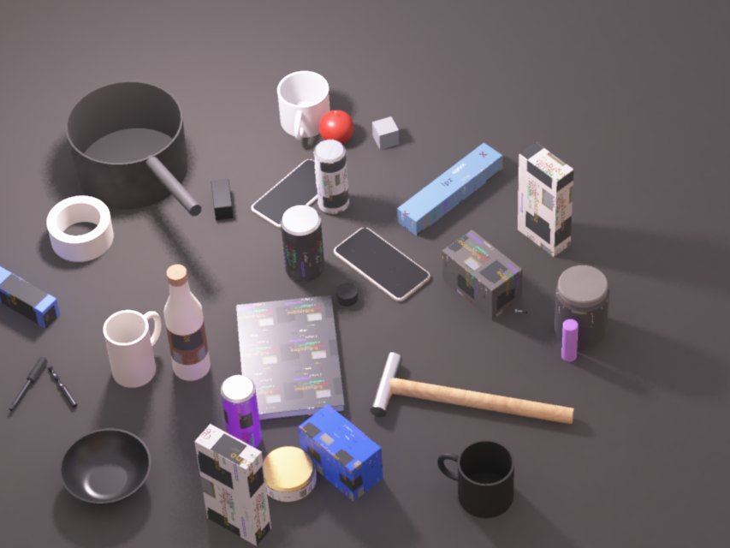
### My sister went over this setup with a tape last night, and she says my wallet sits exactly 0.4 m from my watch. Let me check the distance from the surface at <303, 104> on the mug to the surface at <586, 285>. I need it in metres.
Approx. 0.7 m.

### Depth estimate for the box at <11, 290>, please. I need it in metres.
Approx. 3.6 m.

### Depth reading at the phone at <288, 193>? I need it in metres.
Approx. 3.7 m.

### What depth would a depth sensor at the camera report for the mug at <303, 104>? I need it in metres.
Approx. 3.9 m.

